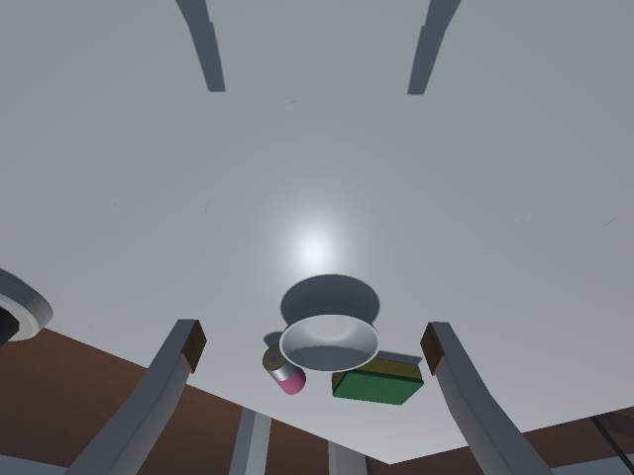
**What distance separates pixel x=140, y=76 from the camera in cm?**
14.8cm

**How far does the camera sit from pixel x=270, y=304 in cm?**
26.4cm

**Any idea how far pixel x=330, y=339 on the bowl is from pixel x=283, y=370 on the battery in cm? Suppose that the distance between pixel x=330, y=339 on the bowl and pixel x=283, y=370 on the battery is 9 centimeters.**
9cm

